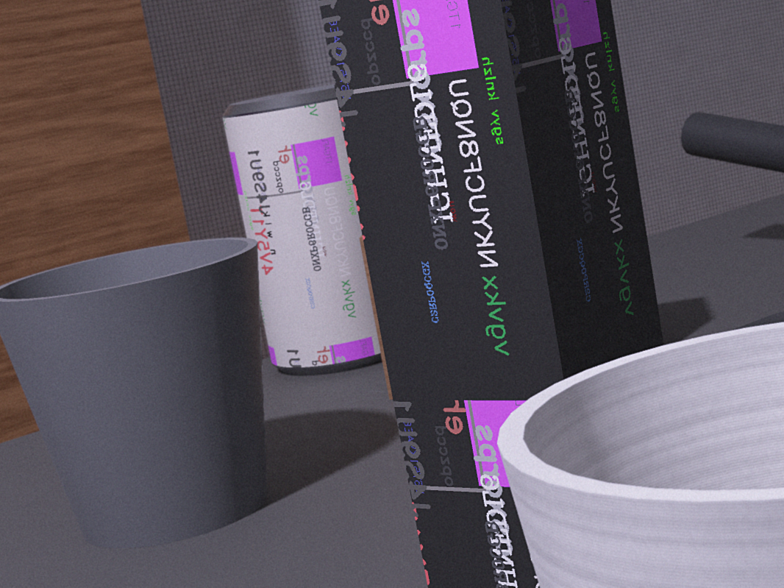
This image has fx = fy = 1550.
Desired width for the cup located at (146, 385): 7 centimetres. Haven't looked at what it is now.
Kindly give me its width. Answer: 7.1 centimetres
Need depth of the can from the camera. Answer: 66.7 centimetres
